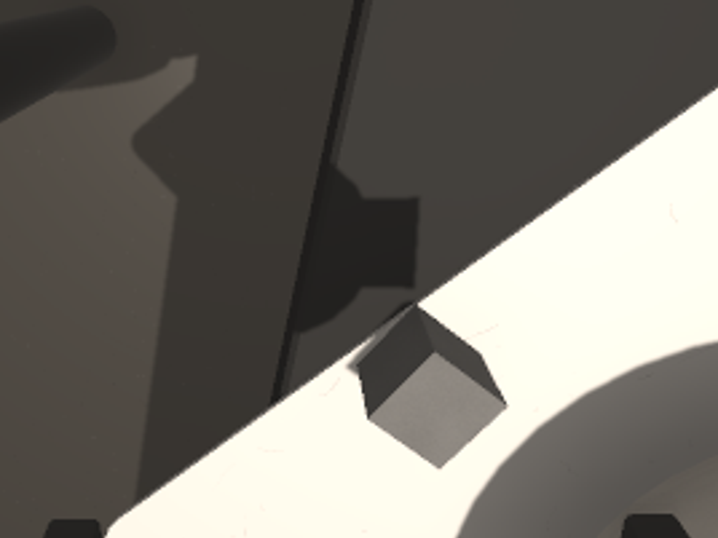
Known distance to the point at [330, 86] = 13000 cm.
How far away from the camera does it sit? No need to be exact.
13000 cm can't be right. It looks like about 100 cm.
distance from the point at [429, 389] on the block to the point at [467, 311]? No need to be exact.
About 3 cm, straight-line.
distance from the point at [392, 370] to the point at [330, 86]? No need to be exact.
Estimated: 86 cm.
